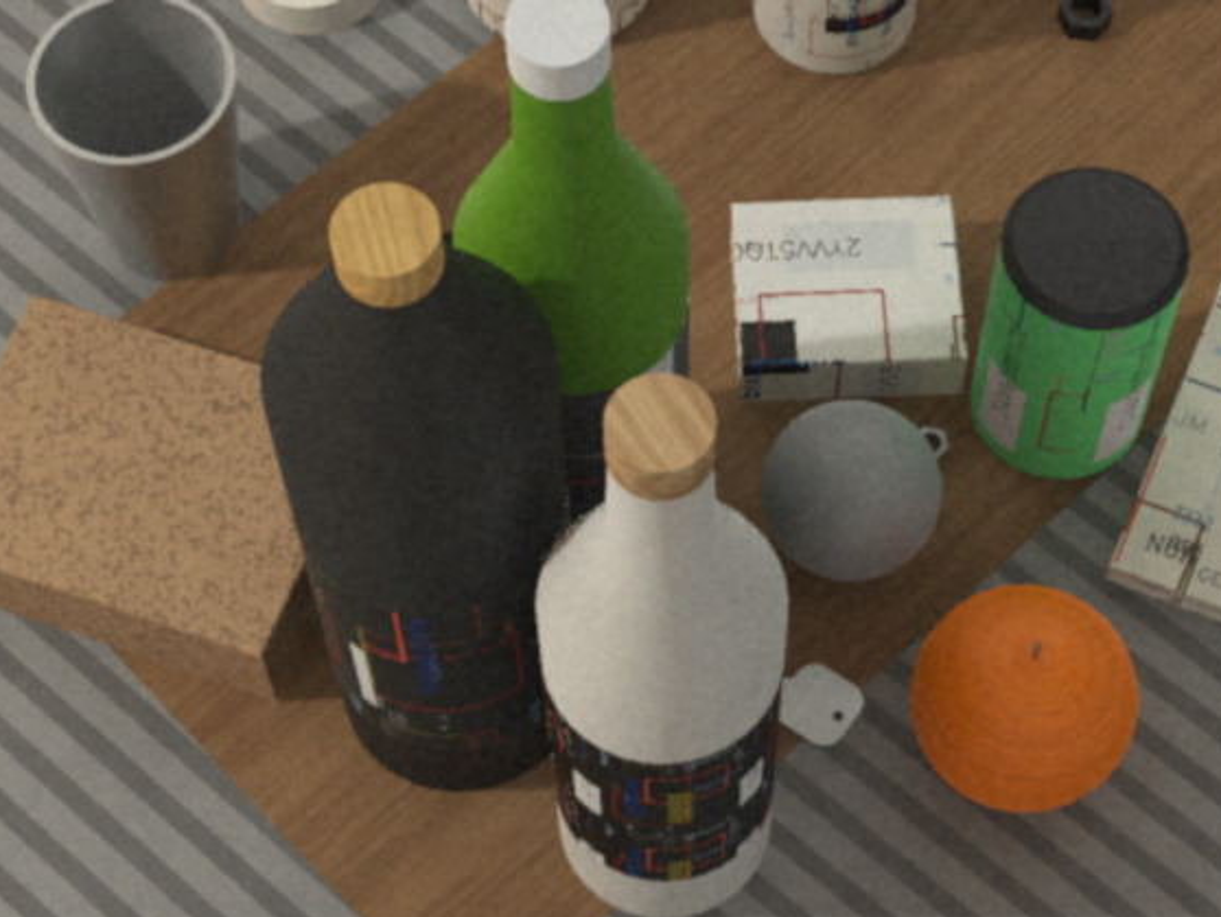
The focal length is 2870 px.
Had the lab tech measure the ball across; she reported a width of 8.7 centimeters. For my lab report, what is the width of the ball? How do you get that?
Actual size = 8.7 cm (your figure)
There's nothing to calculate: the width is 8.7 cm.
